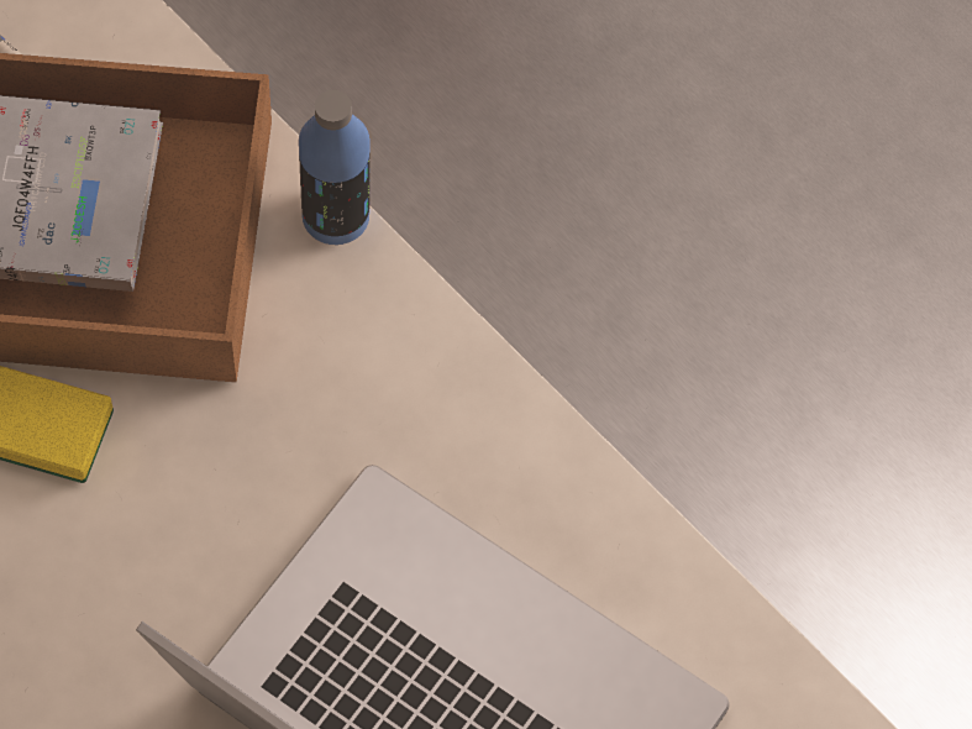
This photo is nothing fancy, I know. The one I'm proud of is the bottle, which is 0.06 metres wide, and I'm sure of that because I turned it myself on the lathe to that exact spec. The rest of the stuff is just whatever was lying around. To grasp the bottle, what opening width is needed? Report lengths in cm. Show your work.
Real size = 6.0 cm (your figure)
So the width is 6.0 cm.
